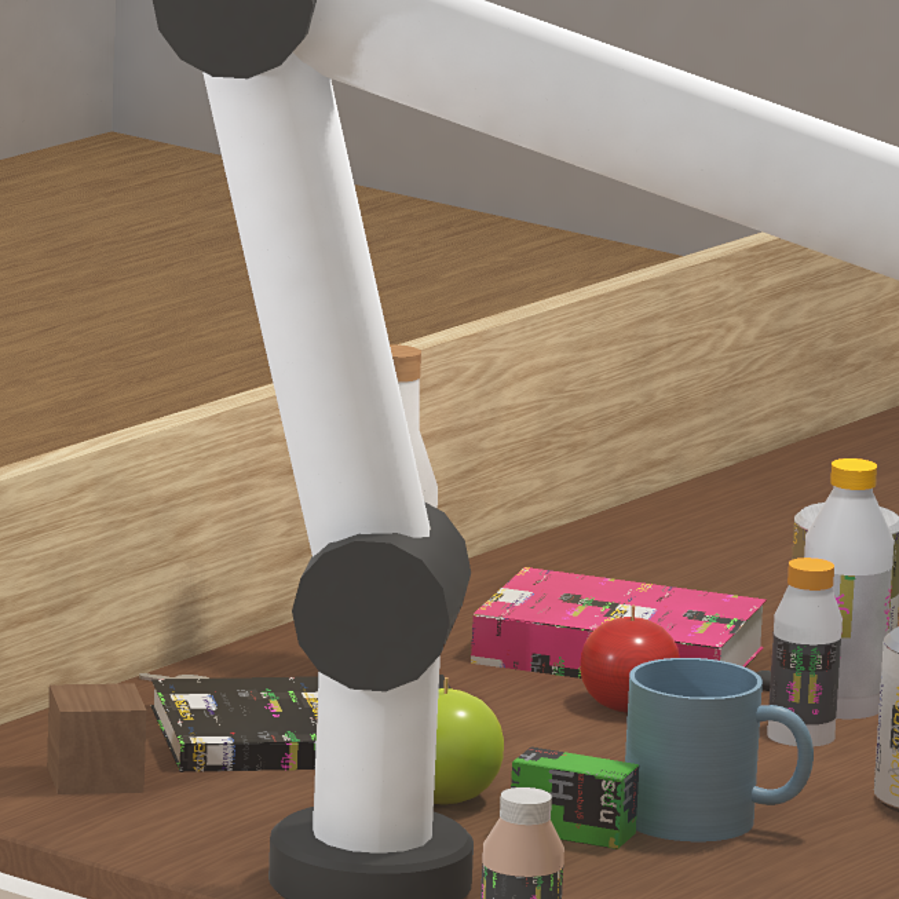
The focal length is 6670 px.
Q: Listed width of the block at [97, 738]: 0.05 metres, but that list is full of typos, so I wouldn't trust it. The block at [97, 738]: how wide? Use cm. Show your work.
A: Distance from the camera ≈ 420.0 cm
Endpoints: (48, 738), (145, 738)
Apparent size = 145 - 48 = 97 px
Real size = distance from the camera · apparent size / focal length = 420.0 · 97 / 6670 = 6.1 cm
